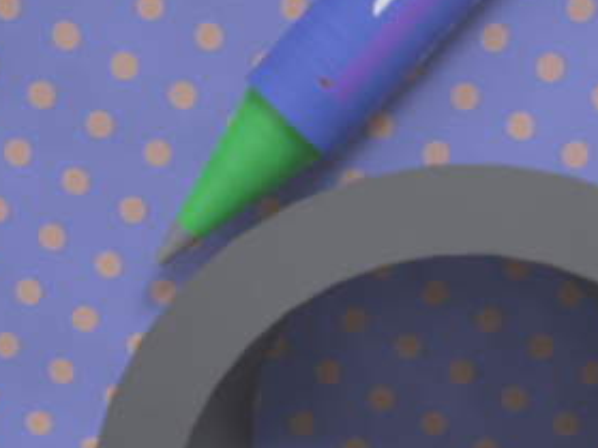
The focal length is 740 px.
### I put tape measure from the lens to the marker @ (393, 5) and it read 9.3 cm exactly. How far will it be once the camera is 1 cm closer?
8.3 cm.

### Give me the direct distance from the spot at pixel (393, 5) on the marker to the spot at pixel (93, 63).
4.5 cm.

